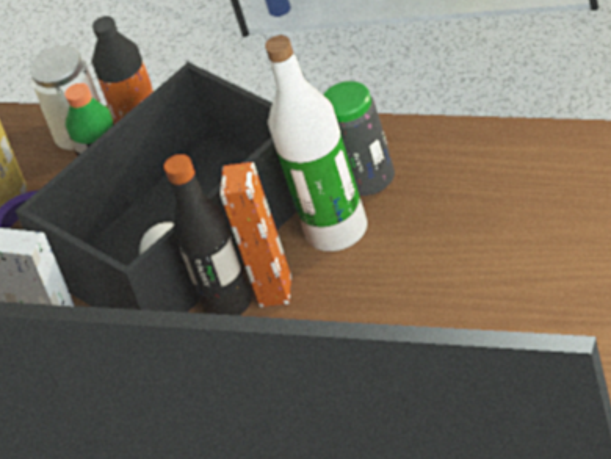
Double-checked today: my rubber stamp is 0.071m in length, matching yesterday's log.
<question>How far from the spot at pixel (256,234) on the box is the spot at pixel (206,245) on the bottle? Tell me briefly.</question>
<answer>I'd say 0.06m.</answer>
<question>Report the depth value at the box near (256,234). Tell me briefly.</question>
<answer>3.26m.</answer>
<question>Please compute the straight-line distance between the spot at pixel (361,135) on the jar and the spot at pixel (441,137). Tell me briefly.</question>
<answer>Approximately 0.16m.</answer>
